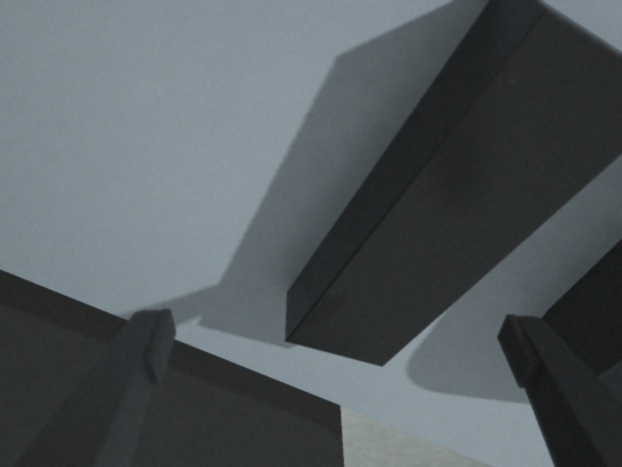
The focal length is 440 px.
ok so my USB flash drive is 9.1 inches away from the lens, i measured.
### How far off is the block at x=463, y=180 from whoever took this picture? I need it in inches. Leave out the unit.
4.6

